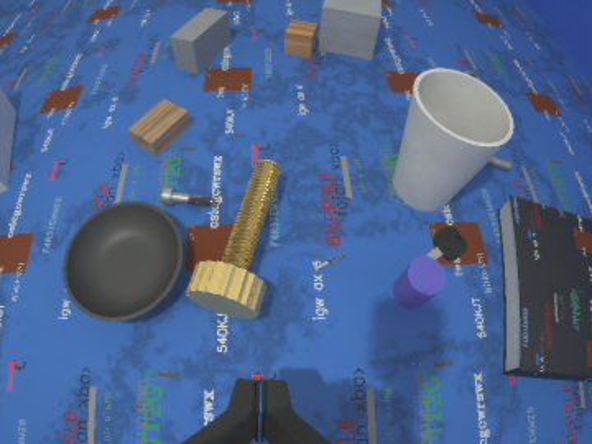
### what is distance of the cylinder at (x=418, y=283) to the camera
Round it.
24 centimeters

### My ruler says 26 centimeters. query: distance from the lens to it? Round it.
26 centimeters

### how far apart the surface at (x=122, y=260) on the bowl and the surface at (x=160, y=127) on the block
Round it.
13 centimeters

